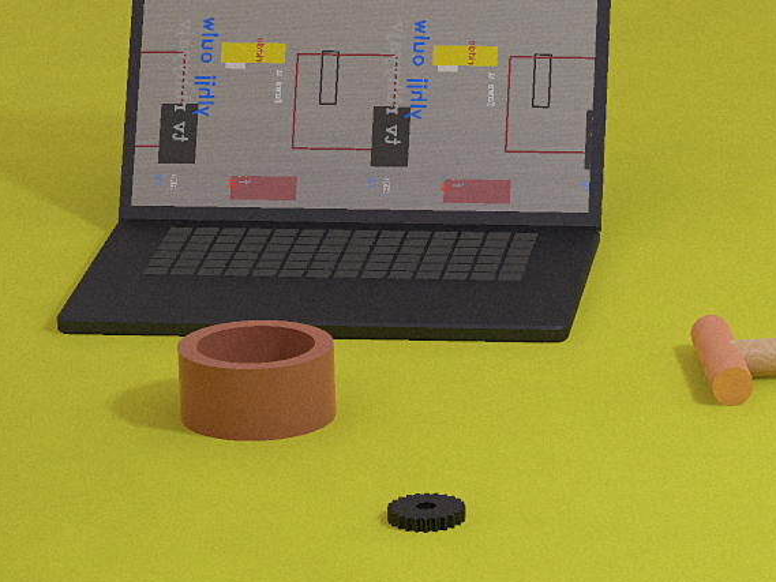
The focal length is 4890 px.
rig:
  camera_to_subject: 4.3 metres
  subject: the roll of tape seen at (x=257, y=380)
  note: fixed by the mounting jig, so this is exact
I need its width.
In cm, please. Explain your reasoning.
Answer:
Depth ≈ 430.0 cm (your figure)
Edges: (179, 384), (334, 377)
Span in pixels = sqrt((334 - 179)^2 + (384 - 377)^2) = 155 px
True span = depth * span in pixels / focal length = 430.0 * 155 / 4890 = 13.6 cm
